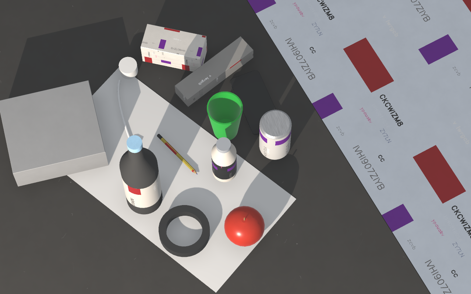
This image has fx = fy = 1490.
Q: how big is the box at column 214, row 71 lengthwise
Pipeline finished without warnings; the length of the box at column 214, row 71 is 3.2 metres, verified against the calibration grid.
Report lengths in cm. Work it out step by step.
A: 3.2 metres can't be right, so I'll go by the picture.
Depth ~ 320.6 cm
Opposite edges: (179, 97), (249, 45)
Size in the image = sqrt((249 - 179)**2 + (97 - 45)**2) = 87 px
True size = depth * size in the image / focal length = 320.6 * 87 / 1490 = 18.7 cm
